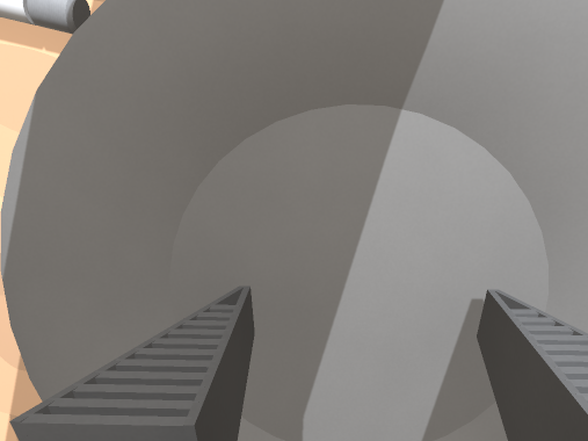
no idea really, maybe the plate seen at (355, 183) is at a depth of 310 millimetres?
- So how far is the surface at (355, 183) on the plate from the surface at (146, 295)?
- 66 millimetres.
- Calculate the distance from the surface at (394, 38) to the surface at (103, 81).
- 67 millimetres.
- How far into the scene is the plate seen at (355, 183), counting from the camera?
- 115 millimetres.
